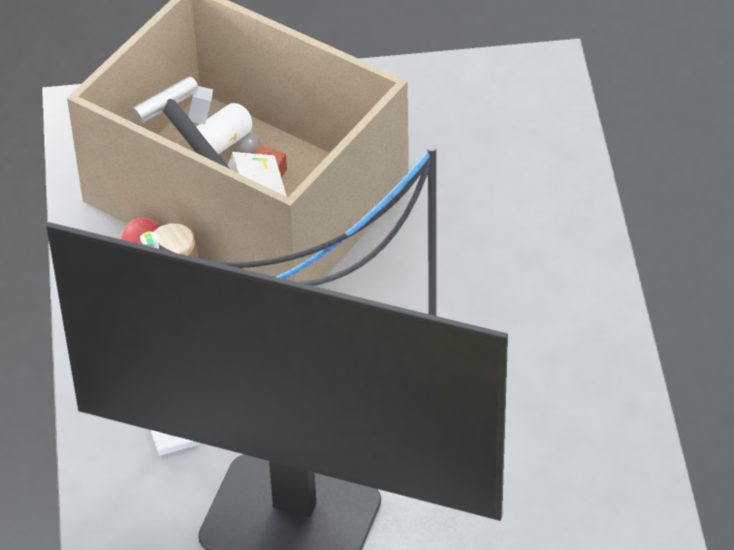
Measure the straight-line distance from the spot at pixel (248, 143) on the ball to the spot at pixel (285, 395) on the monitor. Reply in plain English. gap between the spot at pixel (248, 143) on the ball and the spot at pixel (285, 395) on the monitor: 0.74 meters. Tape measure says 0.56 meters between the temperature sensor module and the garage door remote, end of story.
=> In the real scene, the spot at pixel (248, 143) on the ball and the spot at pixel (285, 395) on the monitor are separated by 0.74 meters, point to point.
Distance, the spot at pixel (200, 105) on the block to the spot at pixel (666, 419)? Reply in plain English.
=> A straight line from the spot at pixel (200, 105) on the block to the spot at pixel (666, 419) would be 0.85 meters long.
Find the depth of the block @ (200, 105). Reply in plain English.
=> The range from the camera to the block @ (200, 105) is 3.78 meters.
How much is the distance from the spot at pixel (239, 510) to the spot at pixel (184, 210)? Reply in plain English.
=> In the real scene, the spot at pixel (239, 510) and the spot at pixel (184, 210) are separated by 0.5 meters, point to point.
